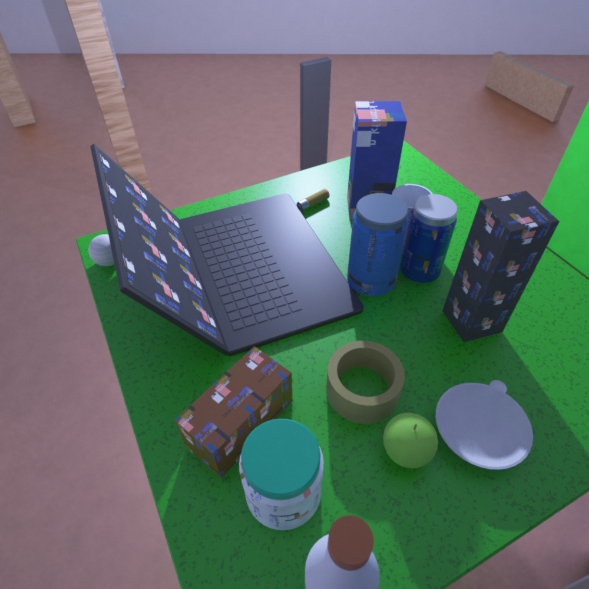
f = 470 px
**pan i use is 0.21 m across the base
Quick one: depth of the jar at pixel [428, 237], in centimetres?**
The jar at pixel [428, 237] has a depth from the camera of 70.7 centimetres.

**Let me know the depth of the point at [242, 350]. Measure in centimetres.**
The depth of the point at [242, 350] is 68.8 centimetres.

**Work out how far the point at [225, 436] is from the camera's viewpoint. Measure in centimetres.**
Measured from the camera, the point at [225, 436] is 52.7 centimetres away.

